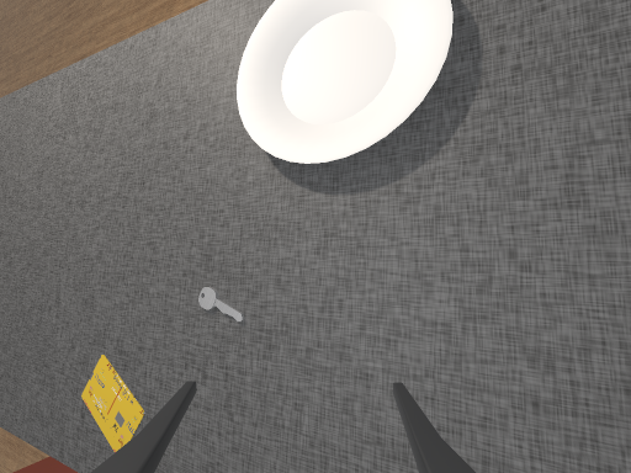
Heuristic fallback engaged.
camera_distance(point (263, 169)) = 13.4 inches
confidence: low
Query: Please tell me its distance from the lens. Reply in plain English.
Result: It's about 9.8 inches away.
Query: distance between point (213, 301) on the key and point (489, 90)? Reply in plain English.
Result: Approximately 10.1 inches.
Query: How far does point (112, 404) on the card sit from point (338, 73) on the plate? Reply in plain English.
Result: Estimated: 14.6 inches.
